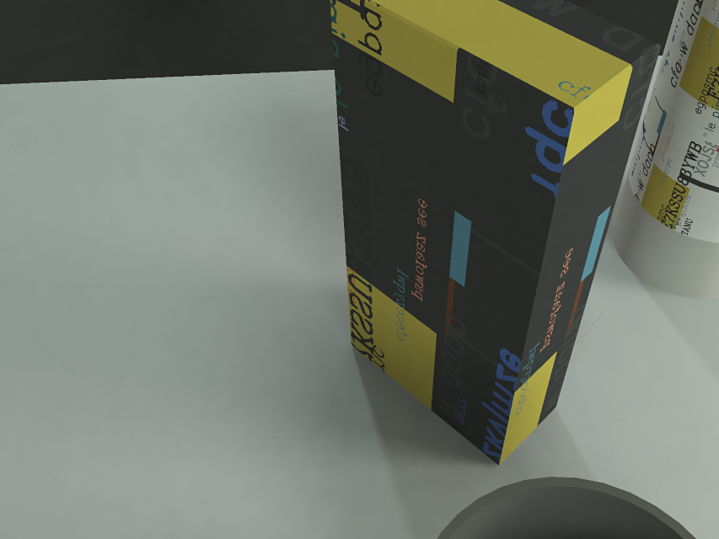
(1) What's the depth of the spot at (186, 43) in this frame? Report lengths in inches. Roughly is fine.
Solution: 86 in.
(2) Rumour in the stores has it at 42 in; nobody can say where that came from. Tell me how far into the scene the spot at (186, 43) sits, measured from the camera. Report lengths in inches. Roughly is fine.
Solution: 86 in.
